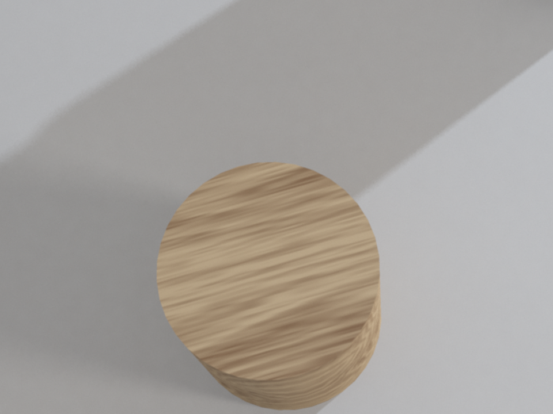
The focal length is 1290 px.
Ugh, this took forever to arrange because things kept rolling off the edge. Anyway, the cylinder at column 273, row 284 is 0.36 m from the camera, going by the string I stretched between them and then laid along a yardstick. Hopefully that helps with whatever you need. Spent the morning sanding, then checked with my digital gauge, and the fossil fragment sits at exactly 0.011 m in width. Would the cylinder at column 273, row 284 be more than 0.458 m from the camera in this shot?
No

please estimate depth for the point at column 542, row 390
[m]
About 0.414 m

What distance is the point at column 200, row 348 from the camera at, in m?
About 0.357 m

